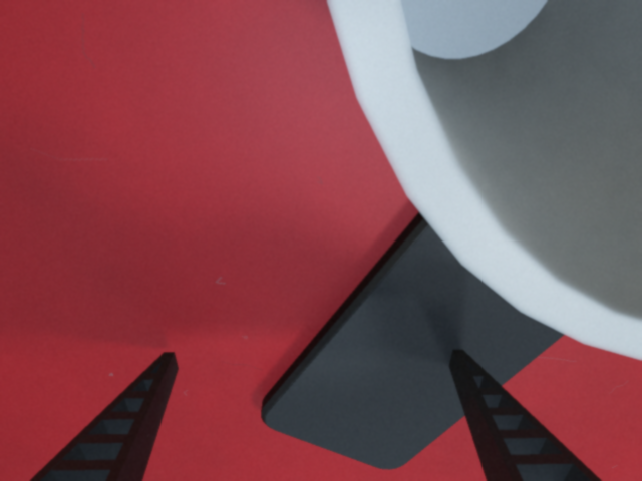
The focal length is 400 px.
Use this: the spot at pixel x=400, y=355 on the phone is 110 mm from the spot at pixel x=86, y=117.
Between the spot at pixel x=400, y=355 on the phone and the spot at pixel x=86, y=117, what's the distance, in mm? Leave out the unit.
110

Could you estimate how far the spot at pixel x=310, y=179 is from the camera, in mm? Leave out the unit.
107

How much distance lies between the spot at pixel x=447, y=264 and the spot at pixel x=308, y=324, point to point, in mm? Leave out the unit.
49

